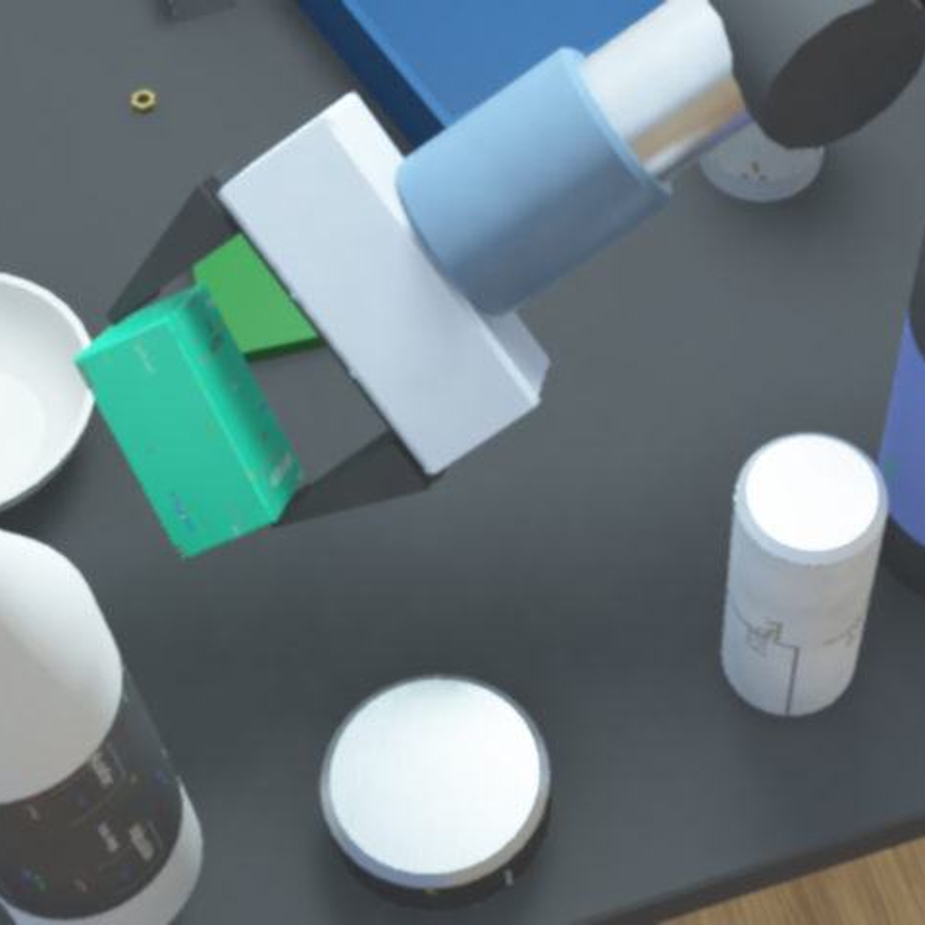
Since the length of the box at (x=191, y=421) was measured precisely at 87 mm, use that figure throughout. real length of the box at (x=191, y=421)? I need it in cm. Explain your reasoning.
Actual size = 8.7 cm (from the question)
There's nothing to calculate: the length is 8.7 cm.
